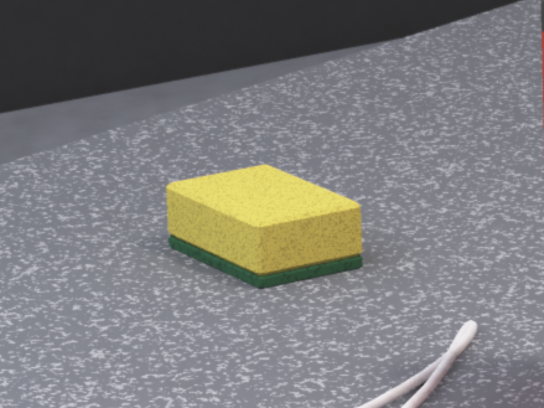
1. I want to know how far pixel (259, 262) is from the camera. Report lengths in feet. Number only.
7
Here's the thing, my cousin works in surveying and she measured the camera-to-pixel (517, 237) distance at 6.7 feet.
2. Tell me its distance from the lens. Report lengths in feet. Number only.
6.7
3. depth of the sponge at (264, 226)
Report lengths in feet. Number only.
6.5
